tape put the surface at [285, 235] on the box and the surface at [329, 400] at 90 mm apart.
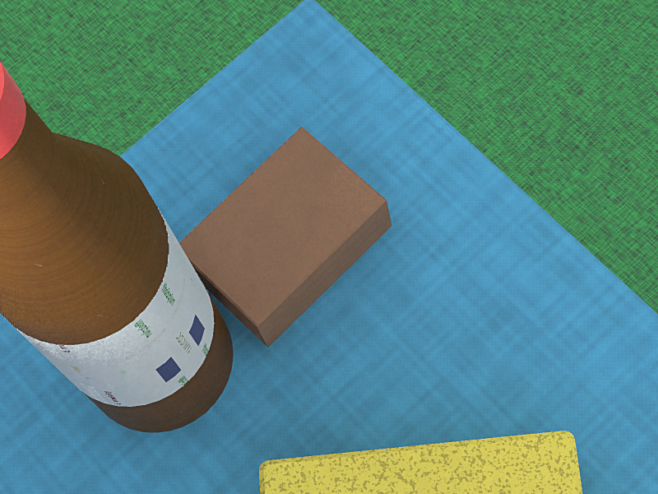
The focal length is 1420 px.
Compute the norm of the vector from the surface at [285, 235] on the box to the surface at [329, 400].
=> 90 mm.
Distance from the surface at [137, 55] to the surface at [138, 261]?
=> Approx. 1420 mm.
